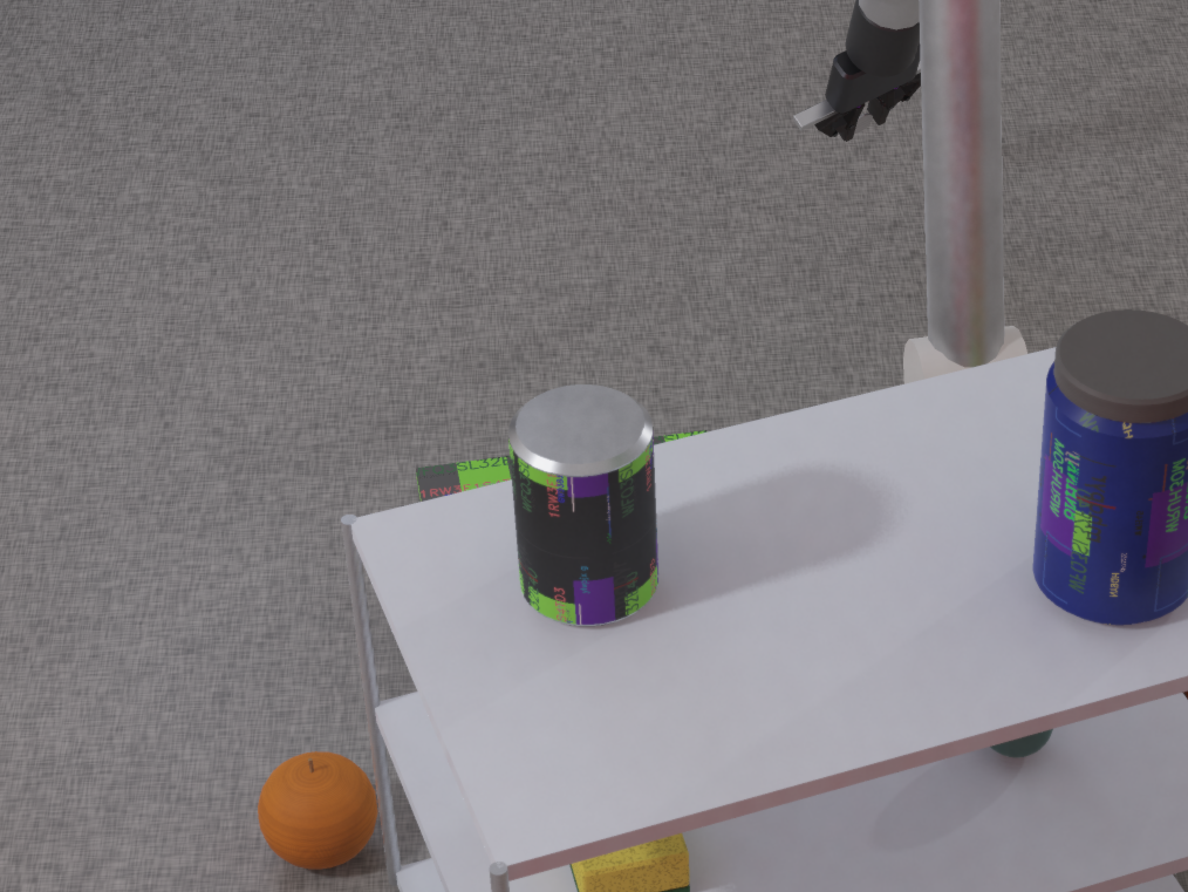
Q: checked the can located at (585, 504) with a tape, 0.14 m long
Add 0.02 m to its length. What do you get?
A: 0.16 m
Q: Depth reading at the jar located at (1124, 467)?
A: 1.58 m
